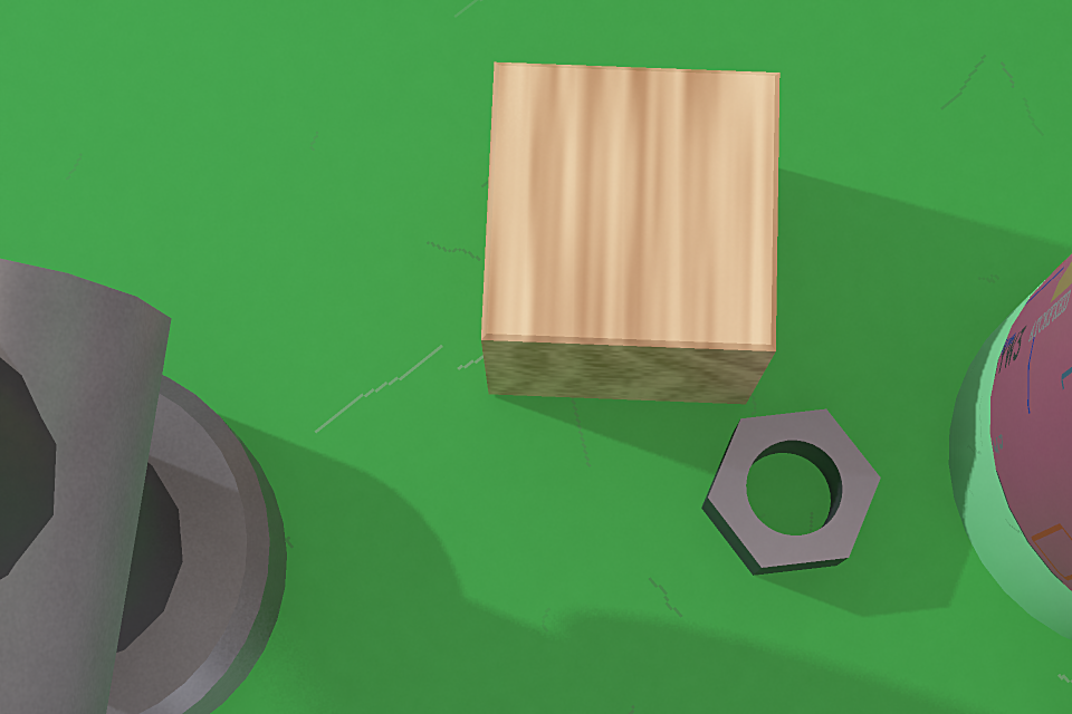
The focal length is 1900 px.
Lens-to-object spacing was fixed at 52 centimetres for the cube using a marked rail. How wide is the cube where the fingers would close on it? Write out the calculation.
Distance from the camera = 52.0 cm (as stated)
Opposite edges: (487, 228), (776, 239)
Apparent size = sqrt((776 - 487)^2 + (239 - 228)^2) = 289 px
Actual size = distance from the camera * apparent size / focal length = 52.0 * 289 / 1900 = 7.9 cm
